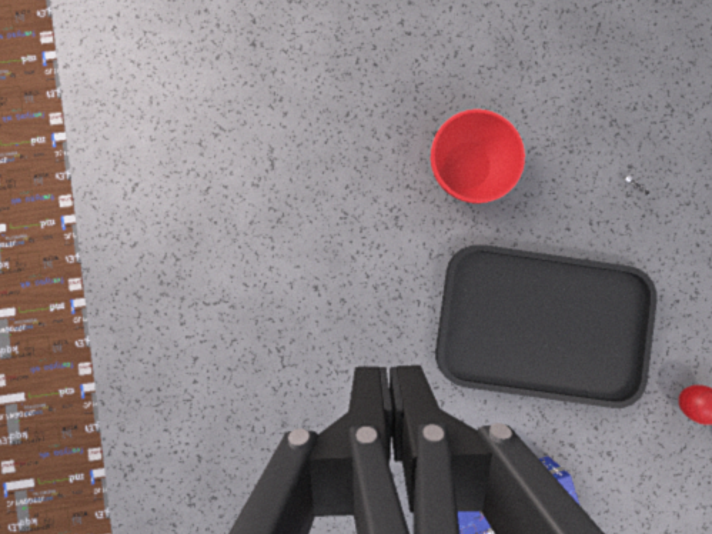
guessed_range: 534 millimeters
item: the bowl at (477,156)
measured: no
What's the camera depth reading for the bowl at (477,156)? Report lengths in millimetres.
422 millimeters
